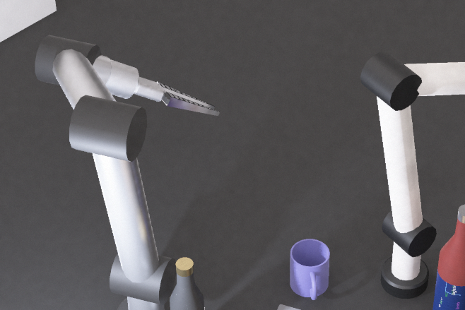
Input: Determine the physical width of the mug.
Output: Probably around 7 centimeters.
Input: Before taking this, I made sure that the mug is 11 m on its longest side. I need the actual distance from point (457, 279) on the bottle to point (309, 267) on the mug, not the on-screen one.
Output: Looks like 29 centimeters.
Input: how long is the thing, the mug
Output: I think there's been a mix-up: it looks like 11 centimeters, not 11 m.
